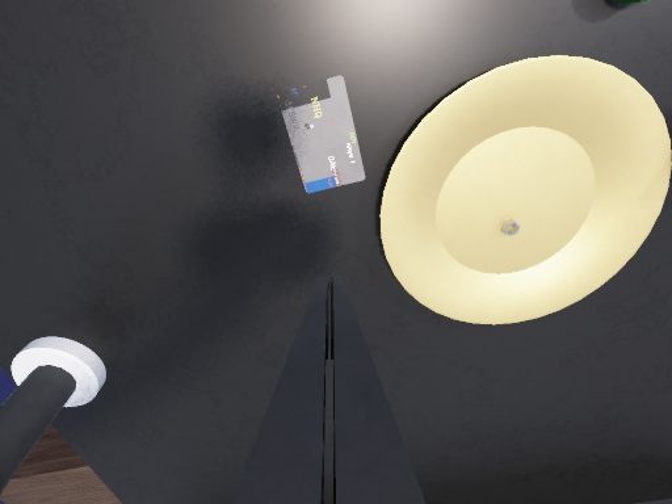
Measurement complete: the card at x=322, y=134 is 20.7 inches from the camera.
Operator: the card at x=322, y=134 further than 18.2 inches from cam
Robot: Yes
